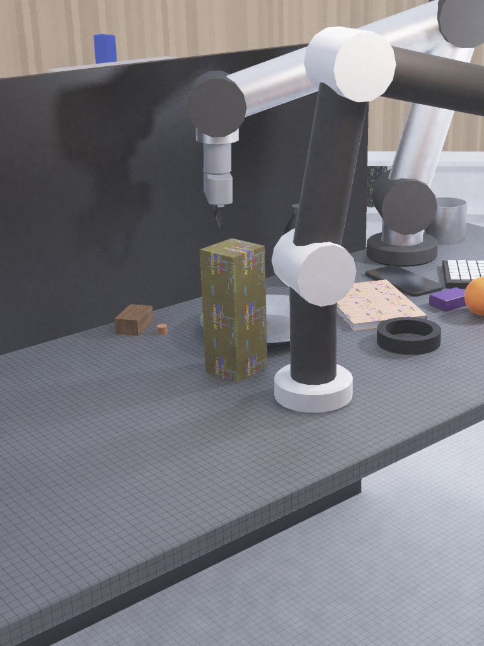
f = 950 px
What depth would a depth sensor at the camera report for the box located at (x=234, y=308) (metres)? It's roughly 1.38 m from the lens.
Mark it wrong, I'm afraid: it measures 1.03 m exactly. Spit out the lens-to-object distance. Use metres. It's 1.03 m away.
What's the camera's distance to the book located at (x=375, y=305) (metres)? 1.25 m from the camera.
